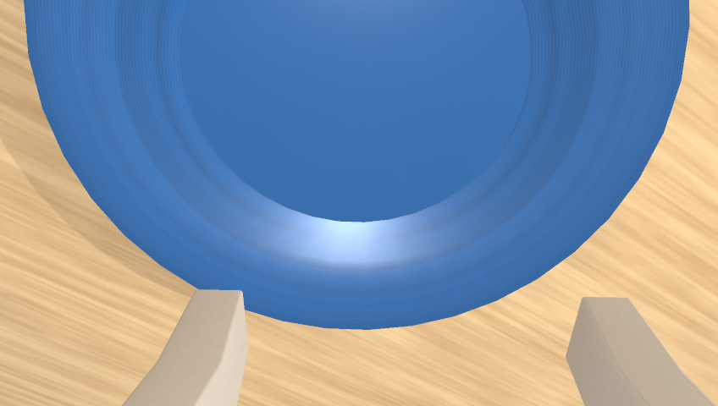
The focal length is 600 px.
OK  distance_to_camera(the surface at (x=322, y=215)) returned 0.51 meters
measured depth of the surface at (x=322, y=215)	0.51 meters
